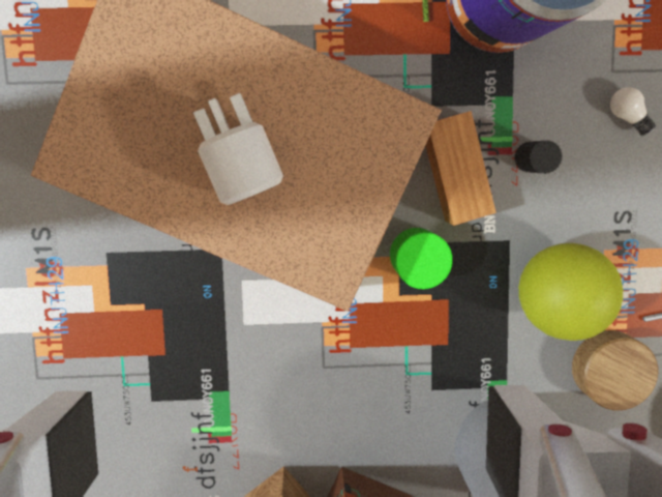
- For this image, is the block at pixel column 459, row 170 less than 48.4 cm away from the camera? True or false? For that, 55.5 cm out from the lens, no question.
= False.
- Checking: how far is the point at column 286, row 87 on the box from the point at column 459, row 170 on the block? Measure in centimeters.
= 17.9
